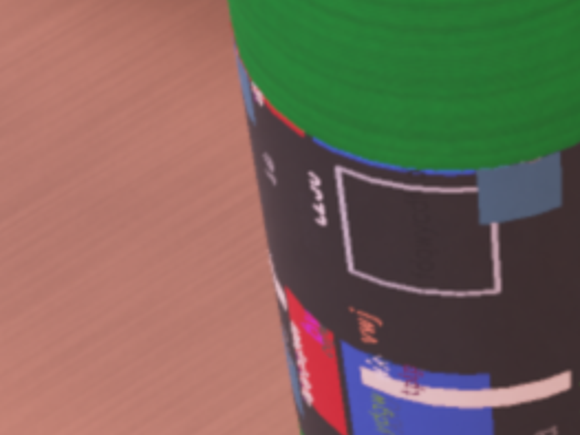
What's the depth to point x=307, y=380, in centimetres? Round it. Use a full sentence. The z-distance from the camera to point x=307, y=380 is 28 cm.
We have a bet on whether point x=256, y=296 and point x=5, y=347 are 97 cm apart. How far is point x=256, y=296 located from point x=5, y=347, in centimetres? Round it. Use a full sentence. A straight line from point x=256, y=296 to point x=5, y=347 would be 3 cm long.
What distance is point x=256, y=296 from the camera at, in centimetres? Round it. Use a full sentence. Seen from the camera, point x=256, y=296 lies at a depth of 33 cm.
